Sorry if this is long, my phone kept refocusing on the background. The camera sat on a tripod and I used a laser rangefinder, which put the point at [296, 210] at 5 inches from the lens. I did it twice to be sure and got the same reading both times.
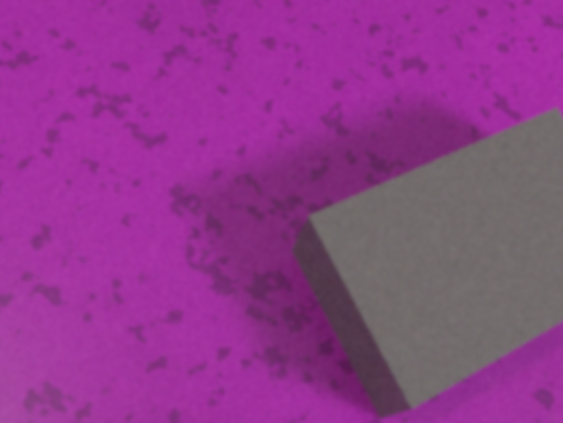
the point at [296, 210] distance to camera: 5 inches
